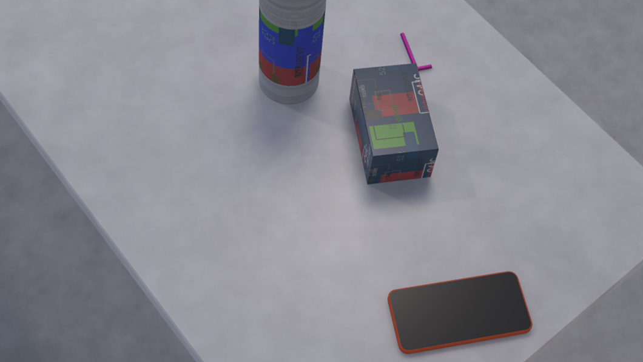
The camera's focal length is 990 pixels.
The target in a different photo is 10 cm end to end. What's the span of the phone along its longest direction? I'd put the phone at 15.1 cm.
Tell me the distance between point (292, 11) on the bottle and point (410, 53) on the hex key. 25 cm or so.
